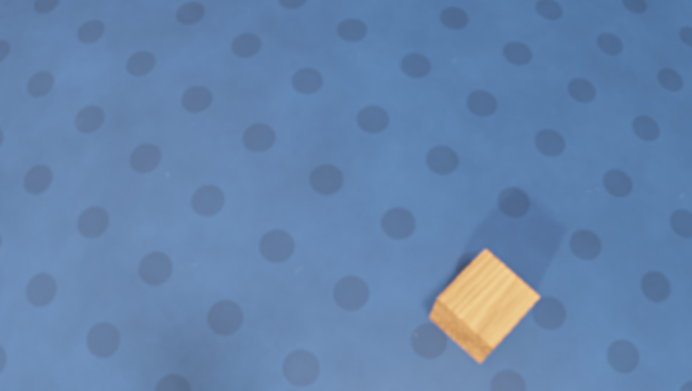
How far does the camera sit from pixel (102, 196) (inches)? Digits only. 16.2
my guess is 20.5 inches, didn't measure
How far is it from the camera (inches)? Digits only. 16.2
